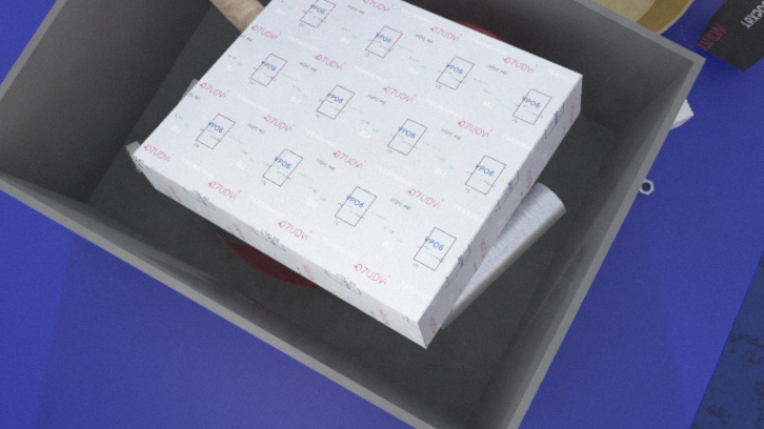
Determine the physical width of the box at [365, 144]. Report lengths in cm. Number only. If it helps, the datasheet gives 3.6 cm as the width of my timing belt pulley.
22.9
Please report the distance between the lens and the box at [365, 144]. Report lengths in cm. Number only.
54.7
